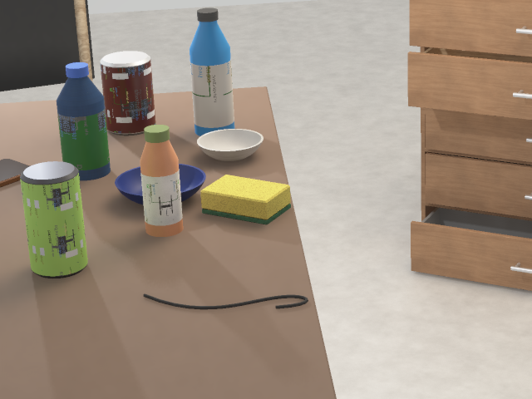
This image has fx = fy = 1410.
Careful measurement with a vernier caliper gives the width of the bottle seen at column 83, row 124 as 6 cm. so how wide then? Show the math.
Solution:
Physical span = 6.0 cm (as stated)
No estimate is needed, so the answer is 6.0 cm.
